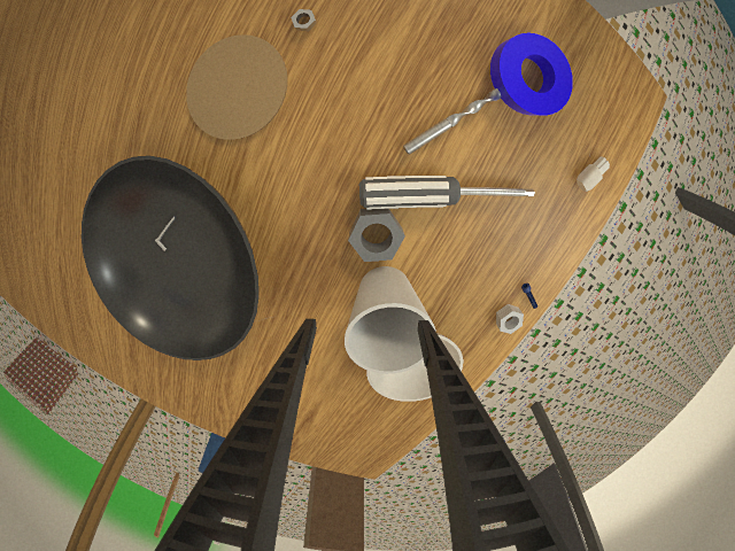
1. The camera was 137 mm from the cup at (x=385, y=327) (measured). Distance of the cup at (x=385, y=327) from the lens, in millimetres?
137 mm
